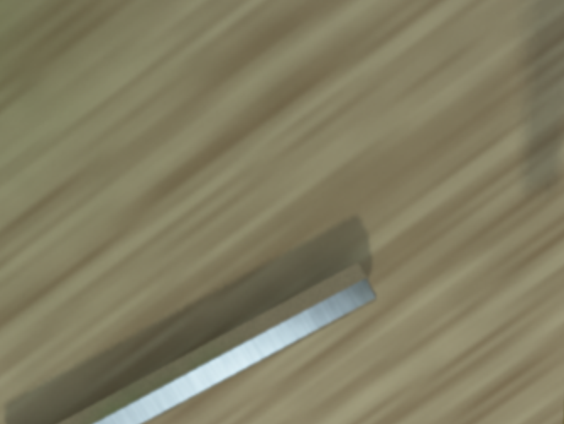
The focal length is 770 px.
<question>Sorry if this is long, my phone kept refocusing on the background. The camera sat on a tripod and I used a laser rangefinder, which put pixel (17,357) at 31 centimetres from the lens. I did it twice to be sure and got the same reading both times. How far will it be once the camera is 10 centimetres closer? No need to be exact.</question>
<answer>Going by the figure you gave, it's 21 centimetres.</answer>
